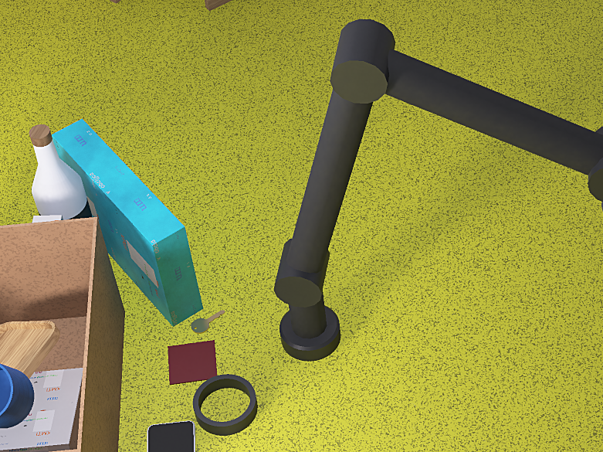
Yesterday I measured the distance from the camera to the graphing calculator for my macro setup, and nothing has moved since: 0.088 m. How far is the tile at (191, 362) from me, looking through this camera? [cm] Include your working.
Physical size ≈ 7.2 cm
Edges: (168, 365), (215, 359)
Apparent size = √((215 − 168)² + (365 − 359)²) = 47 px
Focal length ≈ 1390 px
Distance from the camera = focal length × physical size ÷ apparent size = 1390 × 7.2 ÷ 47 = 212.9 cm
